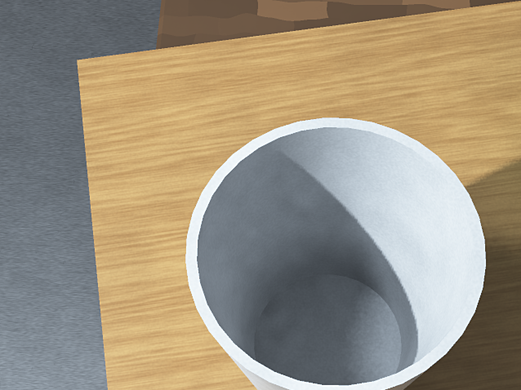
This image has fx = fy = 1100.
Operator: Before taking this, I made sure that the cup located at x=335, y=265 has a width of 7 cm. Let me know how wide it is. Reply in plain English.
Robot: That's given as 7 cm.
